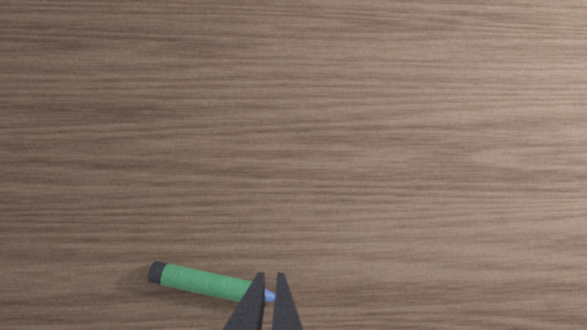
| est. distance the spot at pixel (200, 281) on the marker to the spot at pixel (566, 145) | 39.7 centimeters |
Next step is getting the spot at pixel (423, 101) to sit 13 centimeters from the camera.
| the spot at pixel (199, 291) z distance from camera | 29.3 centimeters |
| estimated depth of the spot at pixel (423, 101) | 36.9 centimeters |
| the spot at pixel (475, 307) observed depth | 32 centimeters |
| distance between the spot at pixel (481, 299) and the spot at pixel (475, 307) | 1 centimeter |
